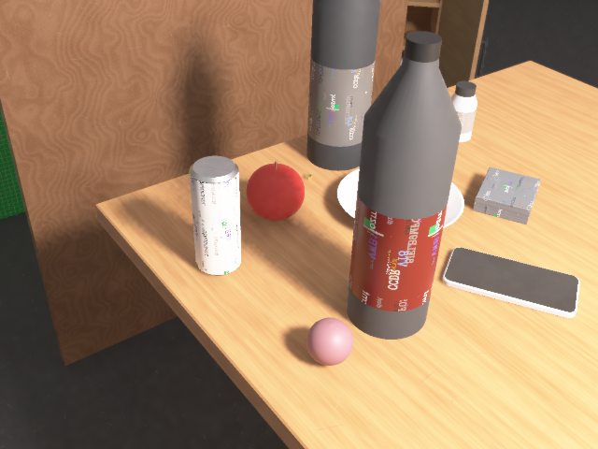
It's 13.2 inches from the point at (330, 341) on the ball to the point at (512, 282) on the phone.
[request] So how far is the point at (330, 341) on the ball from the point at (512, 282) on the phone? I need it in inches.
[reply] 13.2 inches
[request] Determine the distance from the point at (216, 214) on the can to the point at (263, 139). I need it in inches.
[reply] 41.2 inches
